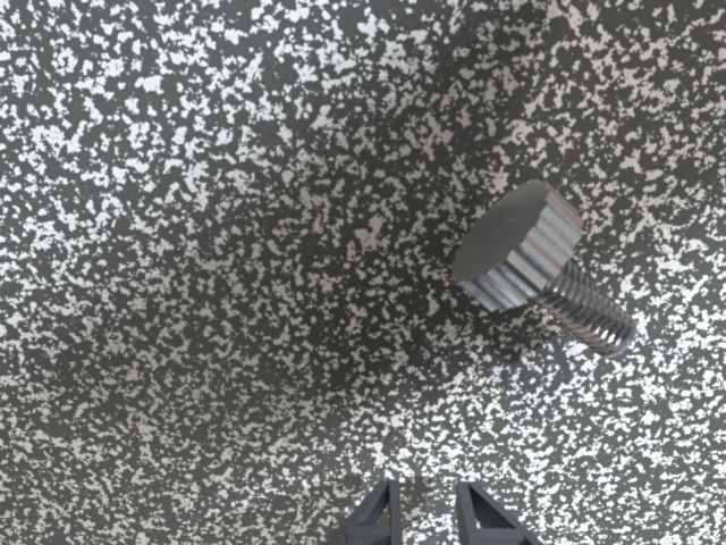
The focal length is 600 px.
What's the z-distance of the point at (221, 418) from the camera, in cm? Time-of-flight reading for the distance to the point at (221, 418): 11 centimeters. 11
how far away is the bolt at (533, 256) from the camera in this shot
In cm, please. 7.7
